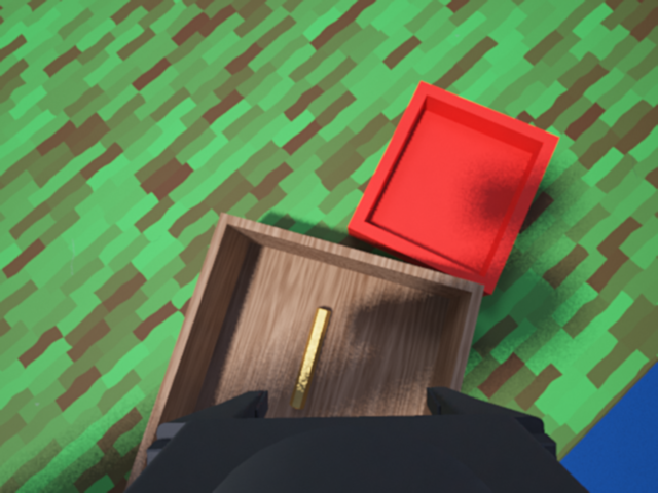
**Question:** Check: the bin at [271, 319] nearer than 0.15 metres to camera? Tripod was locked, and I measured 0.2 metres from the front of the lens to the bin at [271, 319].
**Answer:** no

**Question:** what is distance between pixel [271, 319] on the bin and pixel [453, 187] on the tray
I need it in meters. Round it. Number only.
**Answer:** 0.11

